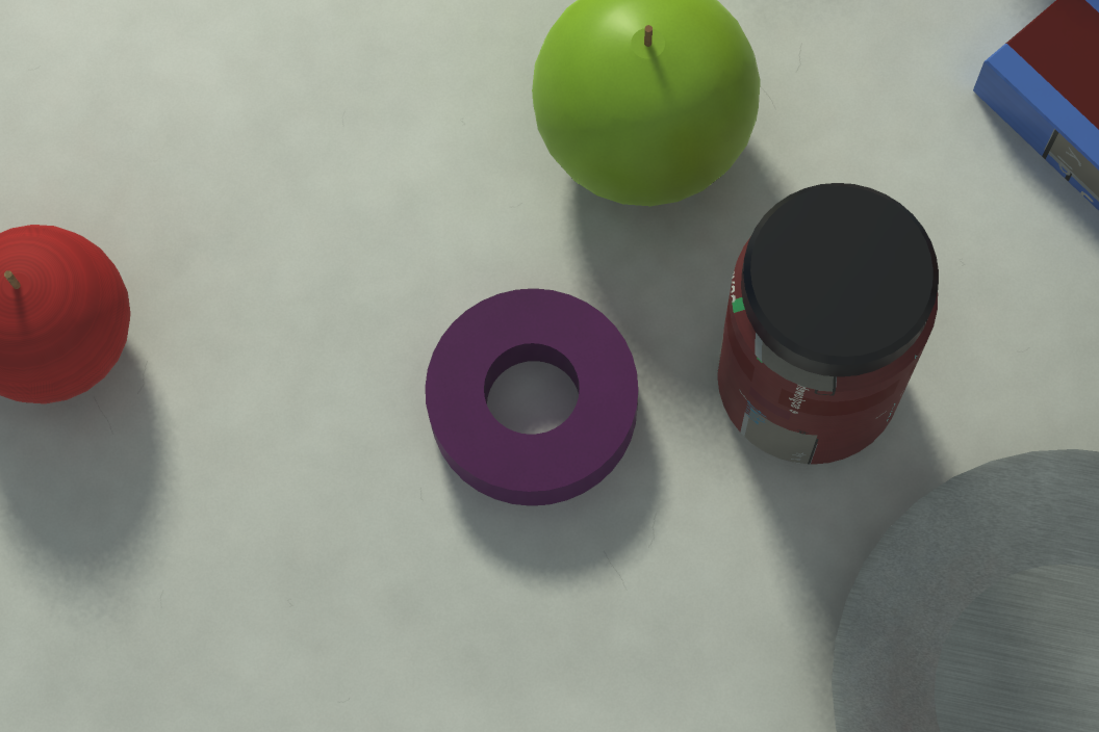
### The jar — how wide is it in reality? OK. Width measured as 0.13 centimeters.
0.13 centimeters can't be right. It looks like about 6 centimeters.

